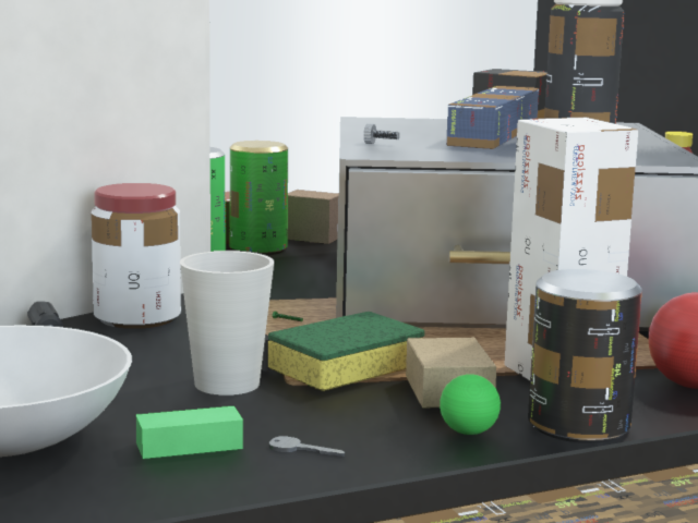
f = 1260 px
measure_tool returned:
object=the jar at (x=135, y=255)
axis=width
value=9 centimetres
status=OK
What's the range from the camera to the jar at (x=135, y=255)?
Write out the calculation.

Physical span ≈ 9.0 cm, as given
Endpoints: (93, 256), (179, 255)
Span in the image = √((179 − 93)² + (256 − 255)²) = 86 px
Depth = focal length × physical span ÷ span in the image = 1260 × 9.0 ÷ 86 = 131.9 cm
